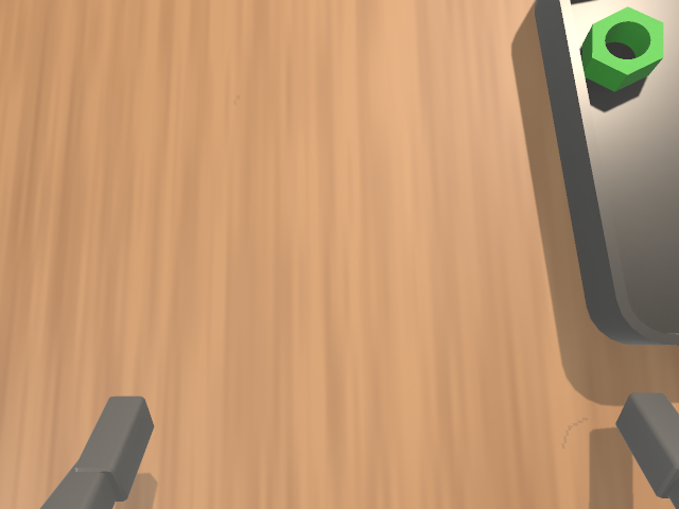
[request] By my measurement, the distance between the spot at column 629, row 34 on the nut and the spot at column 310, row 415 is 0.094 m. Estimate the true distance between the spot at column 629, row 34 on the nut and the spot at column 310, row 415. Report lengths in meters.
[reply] 0.094 m
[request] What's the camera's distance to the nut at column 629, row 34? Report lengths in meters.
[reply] ~0.091 m
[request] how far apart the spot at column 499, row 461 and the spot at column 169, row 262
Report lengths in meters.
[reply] ~0.076 m
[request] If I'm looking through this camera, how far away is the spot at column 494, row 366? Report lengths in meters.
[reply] ~0.089 m
